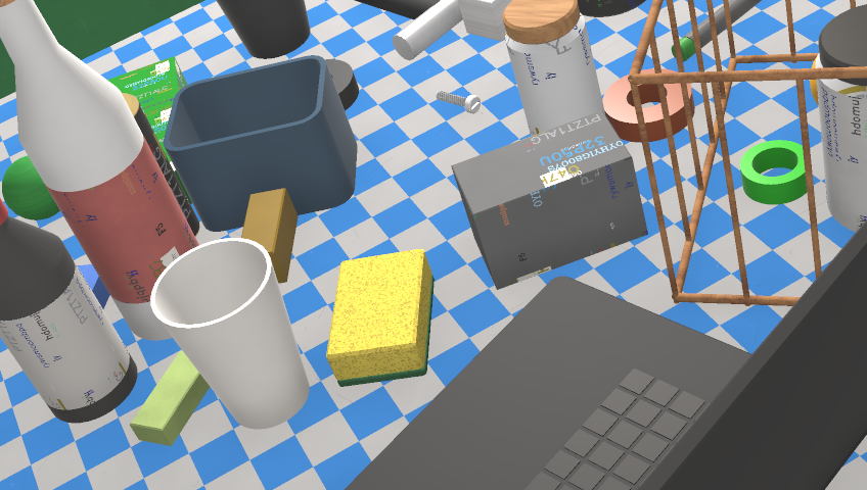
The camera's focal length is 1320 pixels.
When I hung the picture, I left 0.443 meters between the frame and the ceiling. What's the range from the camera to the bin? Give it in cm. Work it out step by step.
Physical size ≈ 14.7 cm
Opposite edges: (173, 165), (349, 125)
Apparent size = √((349 − 173)² + (165 − 125)²) = 180 px
Distance from the camera = focal length × physical size / apparent size = 1320 × 14.7 / 180 = 107.8 cm
